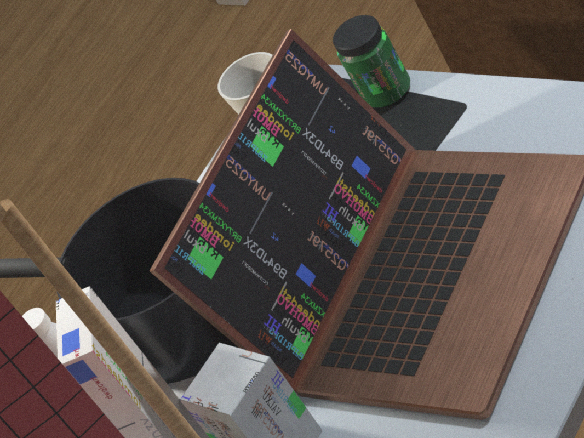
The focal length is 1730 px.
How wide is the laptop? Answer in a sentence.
Measured across, the laptop comes to 35cm.
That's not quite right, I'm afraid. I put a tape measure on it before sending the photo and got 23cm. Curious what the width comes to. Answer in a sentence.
Measured across, the laptop comes to 23cm.
